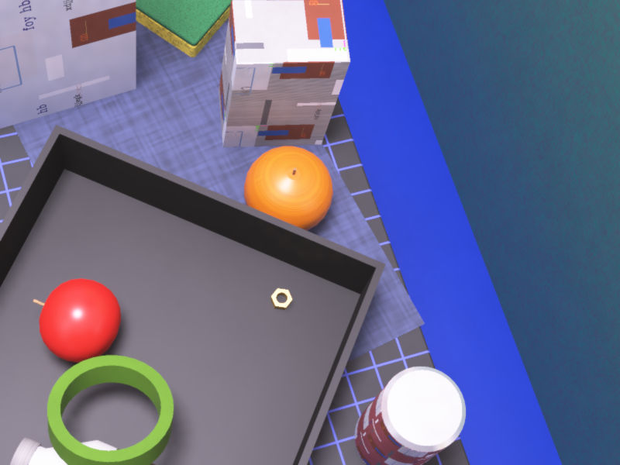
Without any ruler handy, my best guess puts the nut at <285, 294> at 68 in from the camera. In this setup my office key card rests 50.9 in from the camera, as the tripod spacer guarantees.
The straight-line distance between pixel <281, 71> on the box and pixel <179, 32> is 6.8 in.
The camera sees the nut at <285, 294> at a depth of 39.2 in.
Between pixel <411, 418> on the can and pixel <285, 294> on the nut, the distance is 7.5 in.
